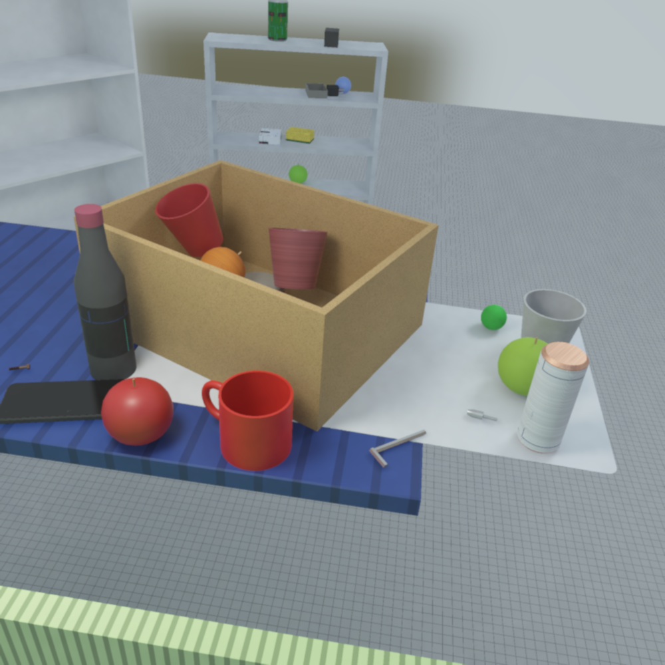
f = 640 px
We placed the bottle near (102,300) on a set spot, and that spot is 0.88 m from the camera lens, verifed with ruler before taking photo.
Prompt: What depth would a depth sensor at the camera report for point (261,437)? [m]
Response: 0.799 m

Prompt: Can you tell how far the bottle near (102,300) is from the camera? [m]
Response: 0.88 m

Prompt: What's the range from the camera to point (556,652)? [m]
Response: 1.513 m

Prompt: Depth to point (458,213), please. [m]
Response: 3.65 m

